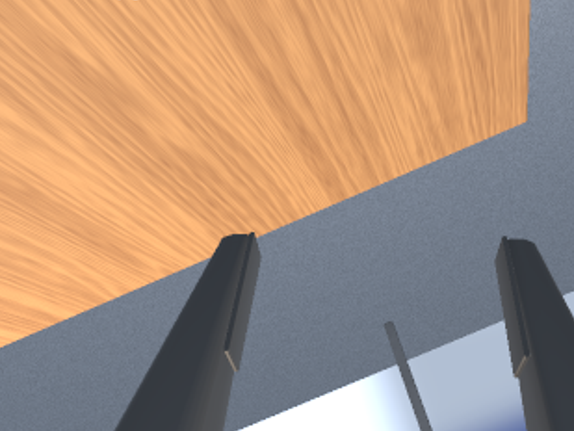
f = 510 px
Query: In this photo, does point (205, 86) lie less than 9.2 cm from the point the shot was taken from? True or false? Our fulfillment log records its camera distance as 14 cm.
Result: false
